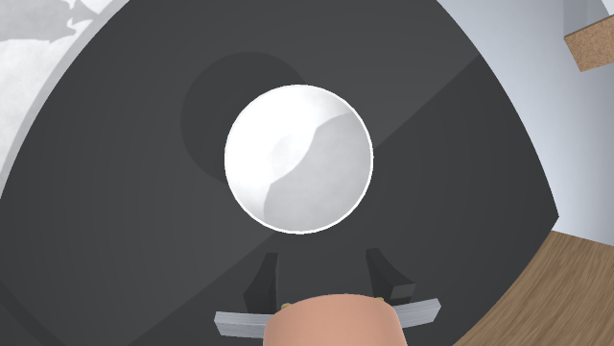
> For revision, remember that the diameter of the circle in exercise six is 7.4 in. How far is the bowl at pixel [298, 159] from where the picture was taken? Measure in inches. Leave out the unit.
12.5
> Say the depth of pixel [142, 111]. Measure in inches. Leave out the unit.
12.2
